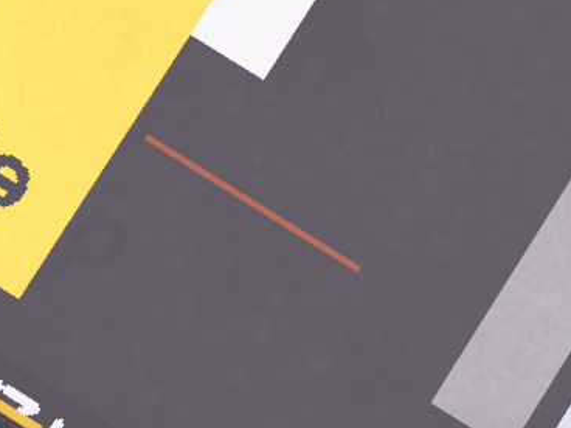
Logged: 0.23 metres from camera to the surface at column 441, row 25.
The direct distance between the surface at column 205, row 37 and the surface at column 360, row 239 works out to 0.022 metres.
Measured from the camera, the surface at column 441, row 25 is 0.23 metres away.
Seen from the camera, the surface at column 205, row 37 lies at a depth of 0.23 metres.
